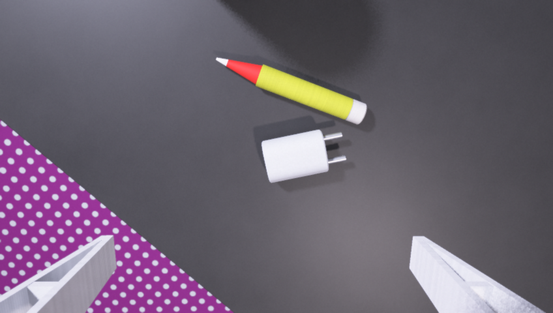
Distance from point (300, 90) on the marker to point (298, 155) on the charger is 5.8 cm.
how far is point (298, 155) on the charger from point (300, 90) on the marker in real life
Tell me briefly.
5.8 cm
